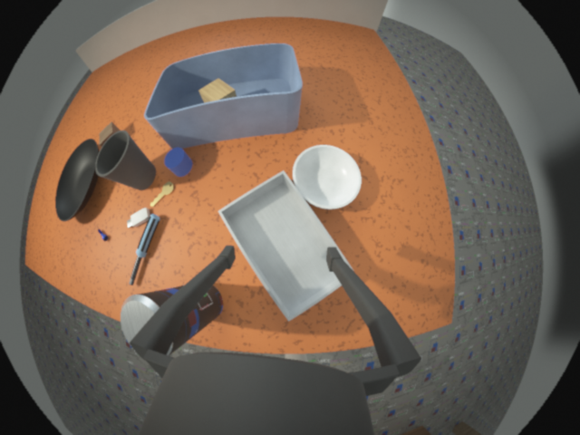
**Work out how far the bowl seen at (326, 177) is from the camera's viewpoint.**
Approx. 263 millimeters.

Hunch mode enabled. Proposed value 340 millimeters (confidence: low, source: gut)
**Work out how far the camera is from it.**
Approx. 263 millimeters.

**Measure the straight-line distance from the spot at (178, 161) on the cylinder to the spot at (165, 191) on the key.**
Approx. 54 millimeters.

